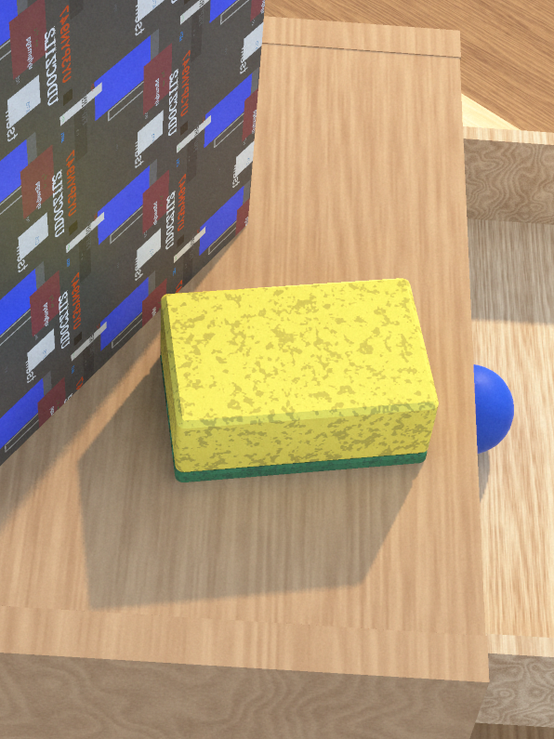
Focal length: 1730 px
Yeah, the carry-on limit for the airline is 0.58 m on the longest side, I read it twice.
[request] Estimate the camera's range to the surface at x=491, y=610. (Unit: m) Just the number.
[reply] 0.712
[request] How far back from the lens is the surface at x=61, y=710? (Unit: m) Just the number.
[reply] 0.624
